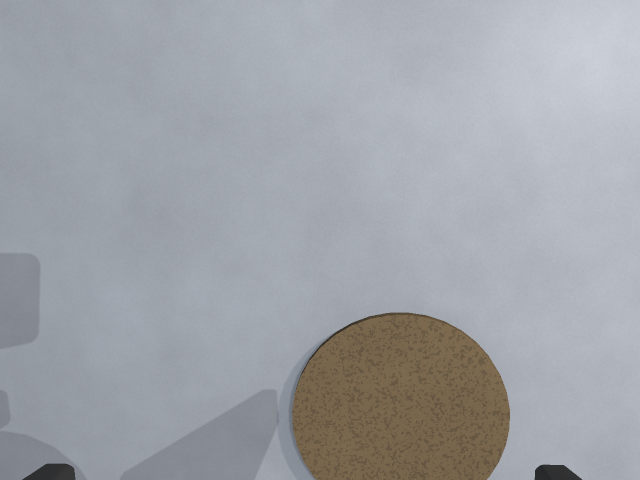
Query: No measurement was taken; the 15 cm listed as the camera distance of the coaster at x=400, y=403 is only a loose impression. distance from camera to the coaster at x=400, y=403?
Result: 27 cm
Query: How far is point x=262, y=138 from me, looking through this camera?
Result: 26 cm
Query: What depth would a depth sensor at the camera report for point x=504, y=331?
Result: 27 cm
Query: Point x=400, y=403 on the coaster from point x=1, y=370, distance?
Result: 18 cm
